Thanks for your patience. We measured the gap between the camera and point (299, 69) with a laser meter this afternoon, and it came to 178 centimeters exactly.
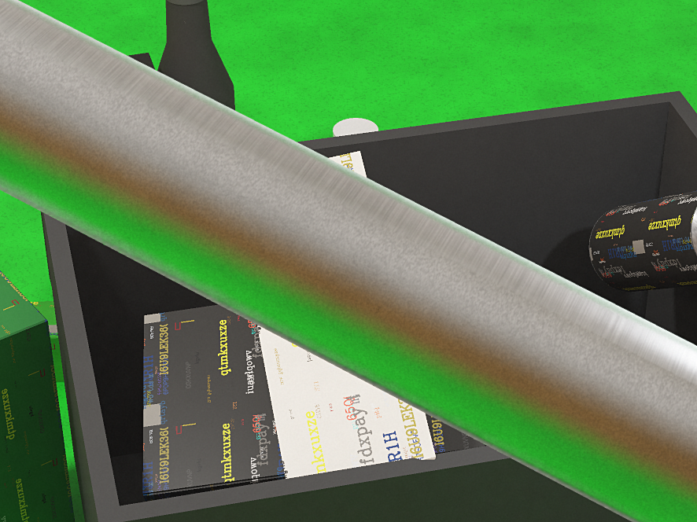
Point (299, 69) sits 178 centimeters from the camera.
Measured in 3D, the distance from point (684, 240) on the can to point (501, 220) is 20 centimeters.
